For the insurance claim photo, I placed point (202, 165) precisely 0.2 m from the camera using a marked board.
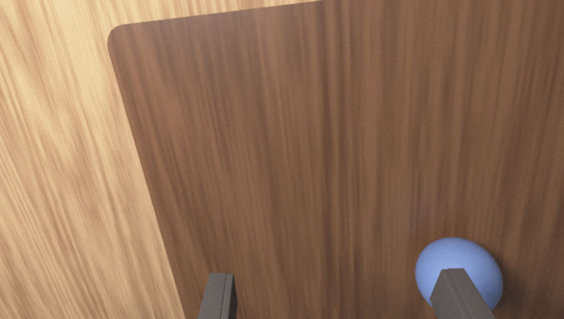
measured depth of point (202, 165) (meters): 0.2
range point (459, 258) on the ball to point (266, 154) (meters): 0.113
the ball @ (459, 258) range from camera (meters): 0.172
